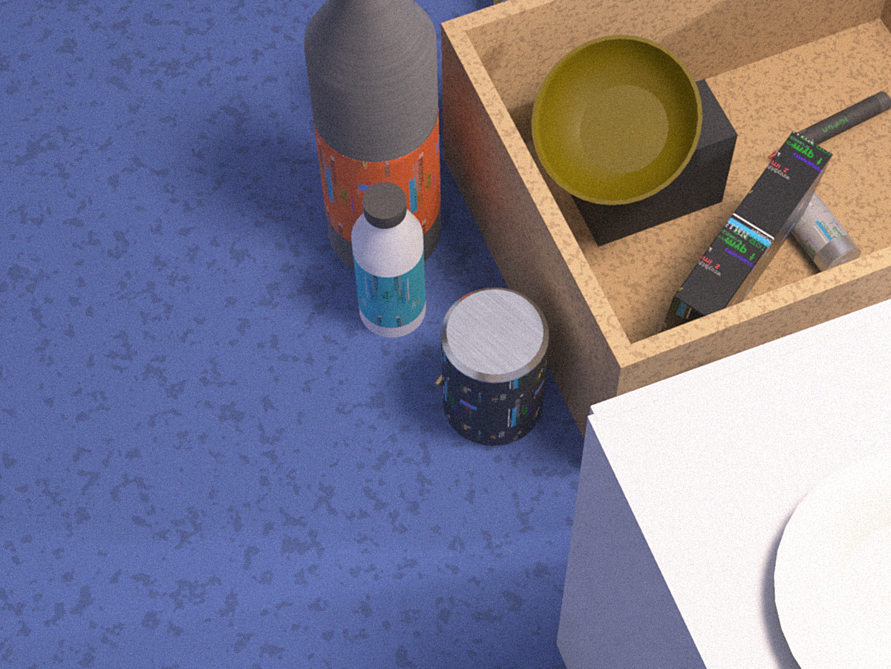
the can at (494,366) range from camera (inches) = 46.3
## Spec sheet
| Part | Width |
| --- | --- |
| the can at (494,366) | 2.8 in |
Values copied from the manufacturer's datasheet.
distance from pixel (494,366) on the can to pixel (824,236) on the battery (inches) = 11.8
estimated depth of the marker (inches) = 54.3
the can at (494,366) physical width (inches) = 2.8
